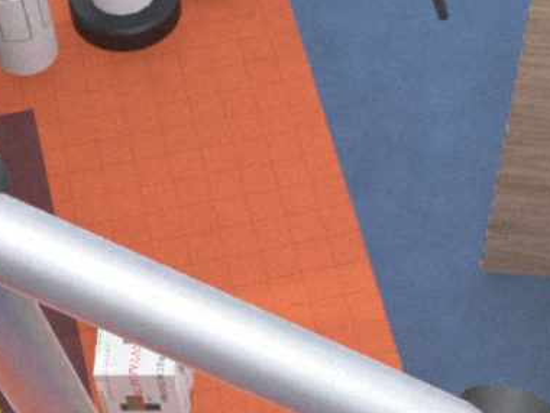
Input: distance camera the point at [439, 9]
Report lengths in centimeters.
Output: 108.7 centimeters, roughly.
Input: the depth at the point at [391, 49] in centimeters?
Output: Its depth is about 236.5 centimeters.
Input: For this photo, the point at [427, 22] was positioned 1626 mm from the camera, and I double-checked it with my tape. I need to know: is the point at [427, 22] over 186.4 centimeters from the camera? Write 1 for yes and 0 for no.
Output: 0
